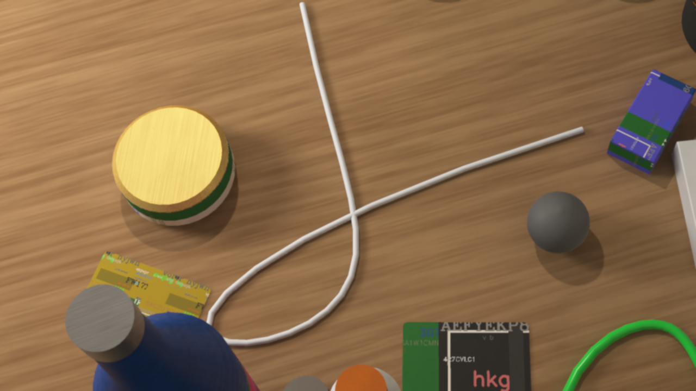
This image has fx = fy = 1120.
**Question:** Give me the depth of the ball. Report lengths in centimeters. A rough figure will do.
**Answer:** 75 cm.

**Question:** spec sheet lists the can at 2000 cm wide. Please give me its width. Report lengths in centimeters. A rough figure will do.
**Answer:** About 8 cm, going by the photo. Is 2000 cm a typo?

